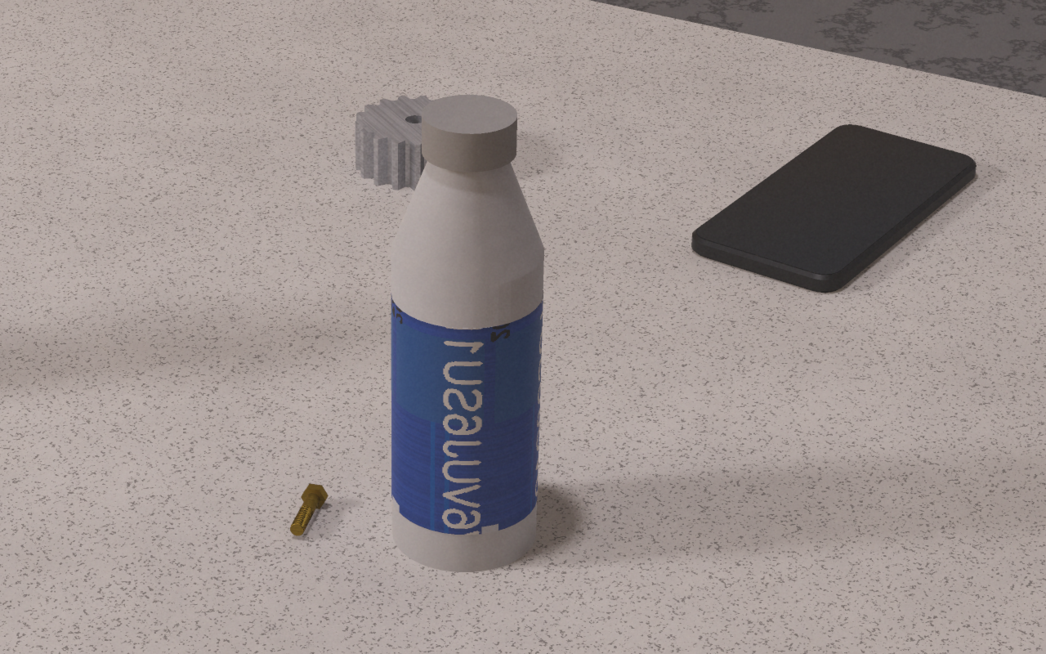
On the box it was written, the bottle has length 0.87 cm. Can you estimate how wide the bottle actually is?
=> Around 4.8 cm
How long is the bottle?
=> It looks closer to 16.1 cm, so I'd double-check that 0.87 cm.
